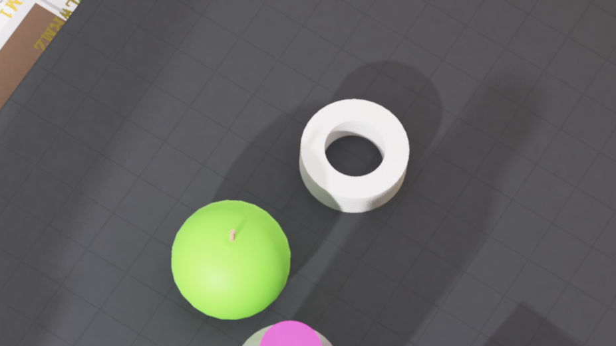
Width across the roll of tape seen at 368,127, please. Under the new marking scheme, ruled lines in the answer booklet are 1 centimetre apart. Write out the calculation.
Distance ≈ 165.2 cm
Endpoints: (301, 150), (407, 161)
Span in the image = √((407 − 301)² + (161 − 150)²) = 107 px
Focal length ≈ 3190 px
True span = distance × span in the image ÷ focal length = 165.2 × 107 ÷ 3190 = 5.5 cm
